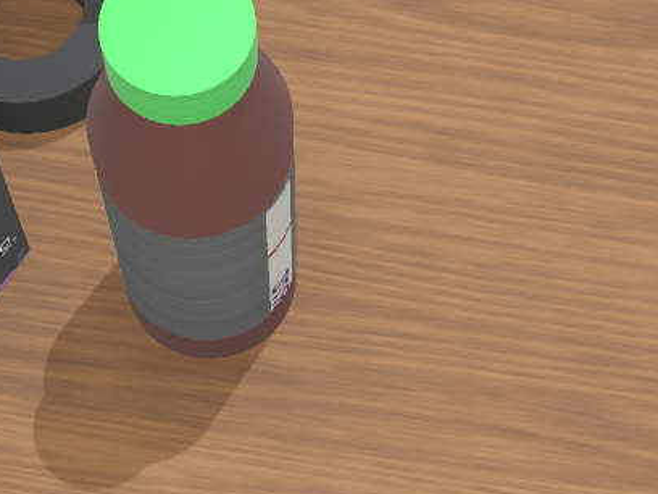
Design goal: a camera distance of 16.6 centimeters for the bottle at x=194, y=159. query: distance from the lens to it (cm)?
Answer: ~38.7 centimeters
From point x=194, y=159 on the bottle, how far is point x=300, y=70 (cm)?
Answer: ~13.7 centimeters
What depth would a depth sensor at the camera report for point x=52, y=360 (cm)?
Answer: ~48.9 centimeters
